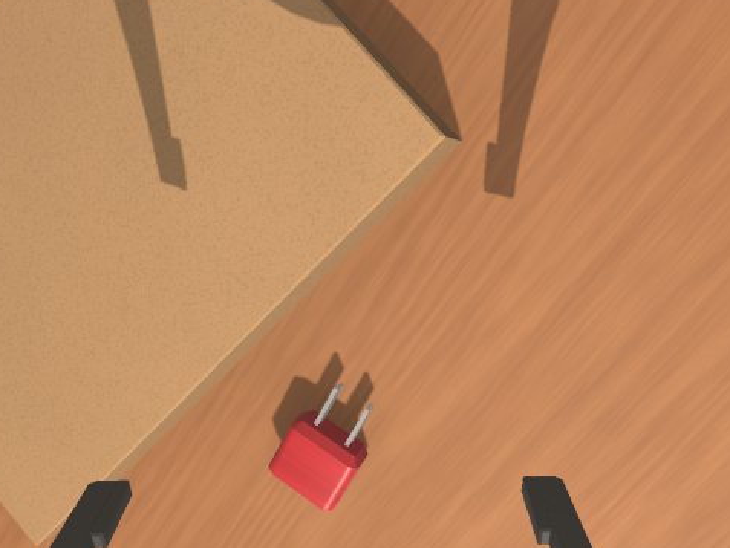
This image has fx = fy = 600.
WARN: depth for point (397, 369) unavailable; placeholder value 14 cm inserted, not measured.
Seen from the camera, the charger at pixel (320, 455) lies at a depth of 19.9 cm.
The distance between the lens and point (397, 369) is 20.3 cm.
